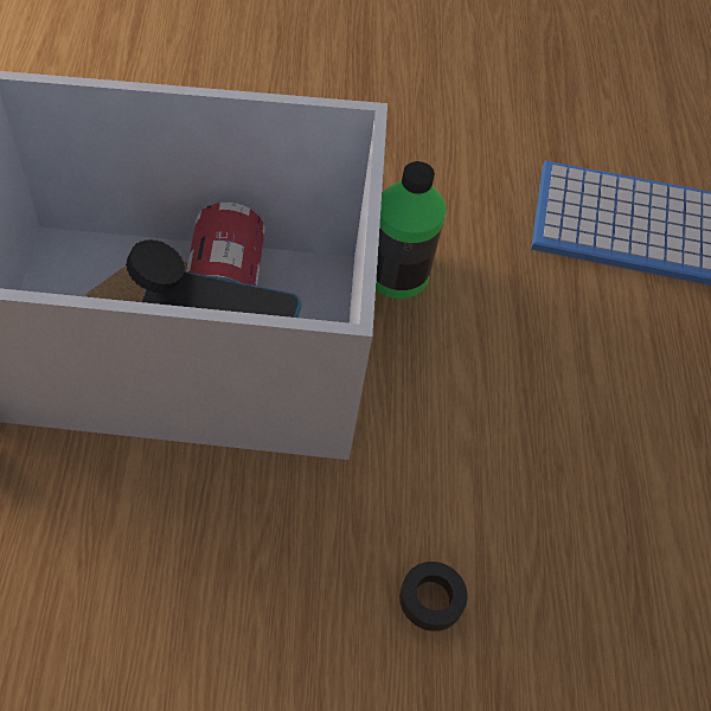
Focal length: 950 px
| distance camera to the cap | 90 cm |
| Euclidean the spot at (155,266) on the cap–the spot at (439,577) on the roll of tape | 38.8 cm |
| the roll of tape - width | 5.7 cm |
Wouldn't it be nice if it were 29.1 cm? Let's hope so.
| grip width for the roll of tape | 5.7 cm |
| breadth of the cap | 5.4 cm |
